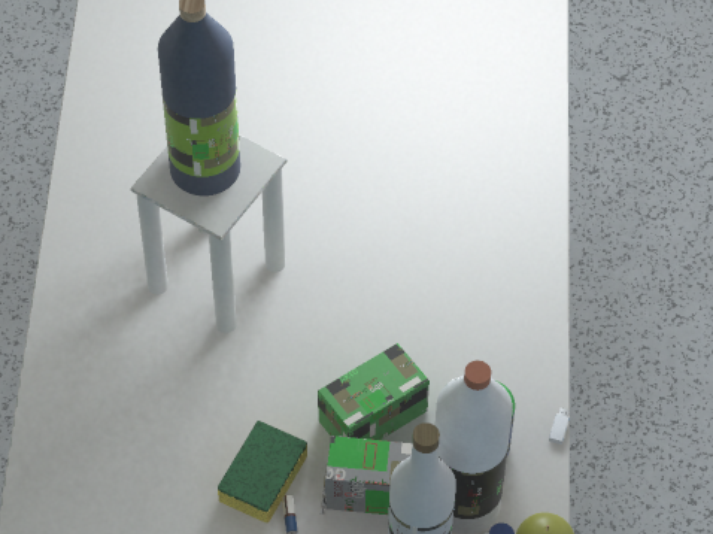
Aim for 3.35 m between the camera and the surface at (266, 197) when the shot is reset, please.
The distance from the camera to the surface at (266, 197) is 2.89 m.
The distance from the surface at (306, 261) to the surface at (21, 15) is 1.41 m.
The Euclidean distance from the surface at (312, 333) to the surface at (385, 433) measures 0.18 m.
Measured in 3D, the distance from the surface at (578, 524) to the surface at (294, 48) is 0.95 m.
